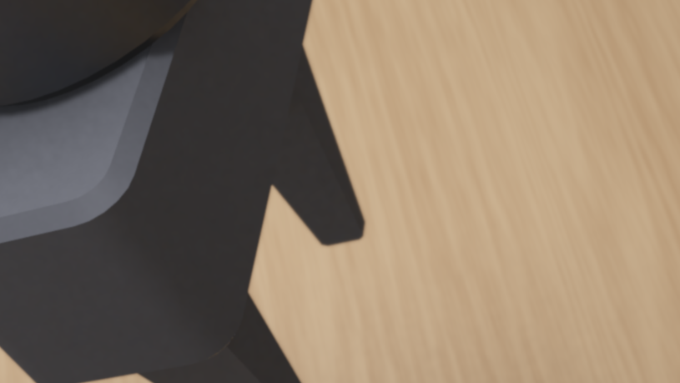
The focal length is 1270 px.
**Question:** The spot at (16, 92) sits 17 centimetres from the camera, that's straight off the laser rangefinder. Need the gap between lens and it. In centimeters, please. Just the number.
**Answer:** 17

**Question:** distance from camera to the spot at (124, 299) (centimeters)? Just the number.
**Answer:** 16.4

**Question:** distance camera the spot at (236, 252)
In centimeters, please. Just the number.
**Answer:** 17.7

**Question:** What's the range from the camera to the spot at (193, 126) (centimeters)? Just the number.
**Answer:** 17.3

